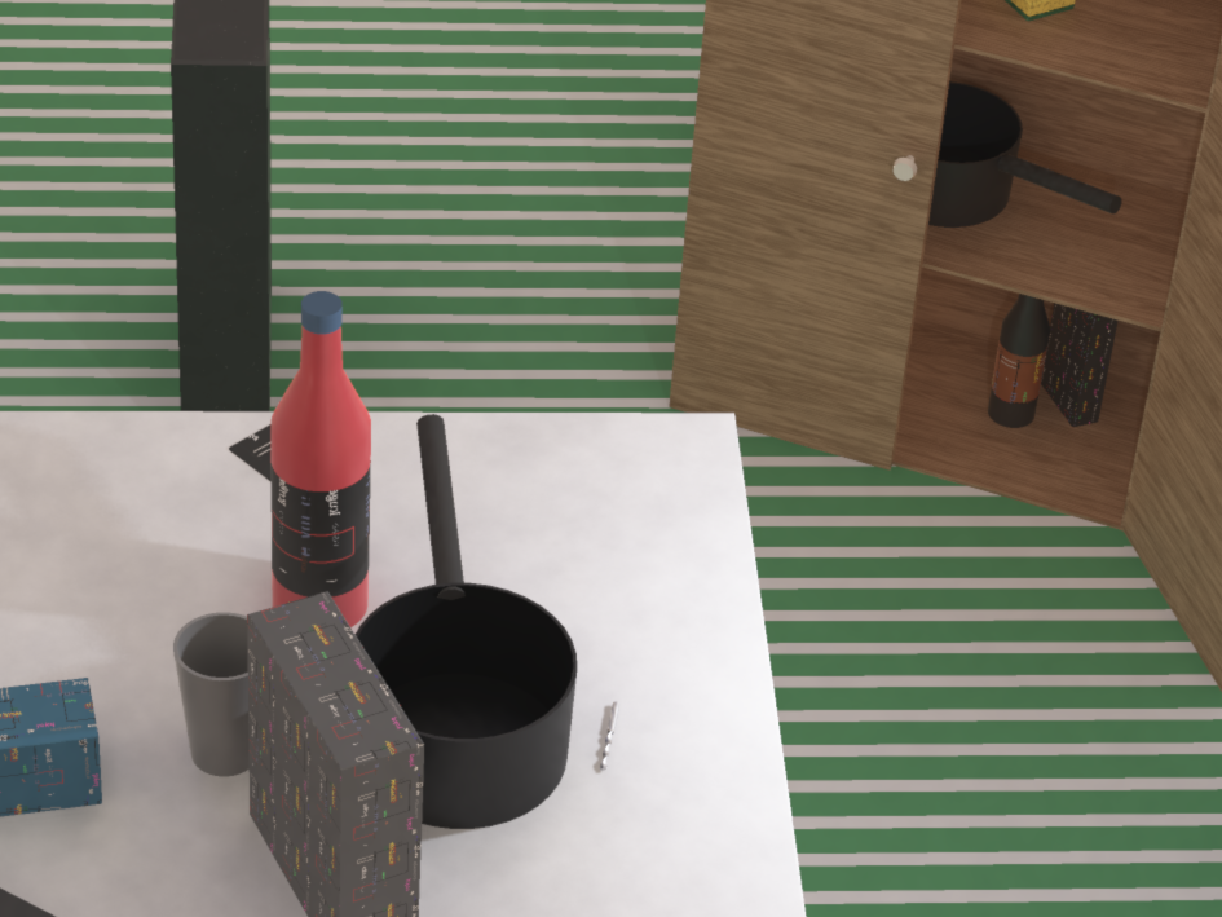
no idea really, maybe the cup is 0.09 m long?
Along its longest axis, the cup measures 0.12 m.
